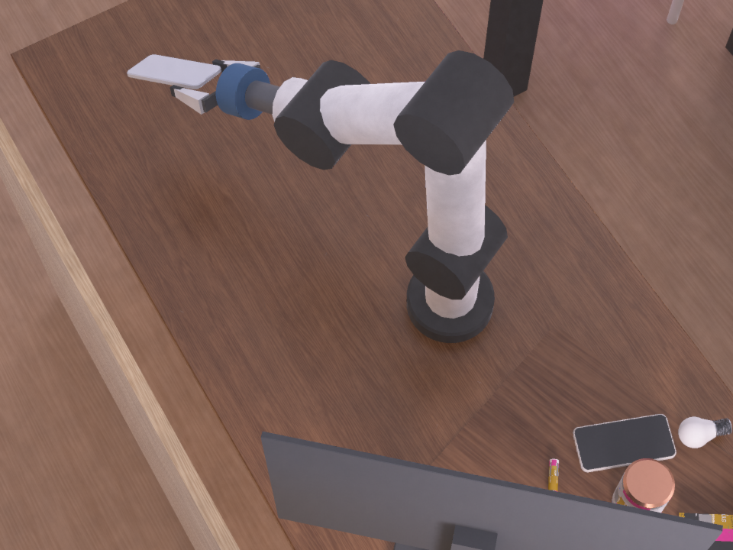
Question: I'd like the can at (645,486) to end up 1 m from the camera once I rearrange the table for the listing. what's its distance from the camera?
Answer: 1.94 m

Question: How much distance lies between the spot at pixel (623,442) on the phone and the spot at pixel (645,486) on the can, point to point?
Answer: 0.14 m

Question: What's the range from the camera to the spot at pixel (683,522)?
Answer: 1.56 m

